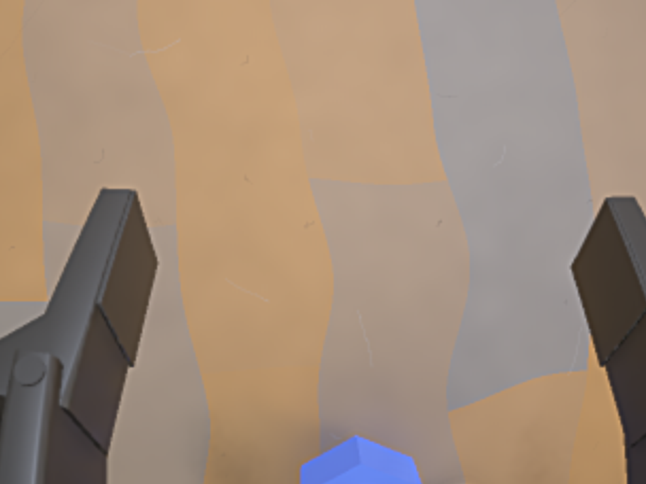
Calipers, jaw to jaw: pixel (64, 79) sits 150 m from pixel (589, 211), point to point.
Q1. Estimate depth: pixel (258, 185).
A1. 148 millimeters

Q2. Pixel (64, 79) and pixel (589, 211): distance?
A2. About 153 millimeters, going by the photo. Is 150 m a typo?

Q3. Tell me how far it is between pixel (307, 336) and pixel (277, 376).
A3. 14 millimeters

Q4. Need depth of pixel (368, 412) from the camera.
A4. 157 millimeters

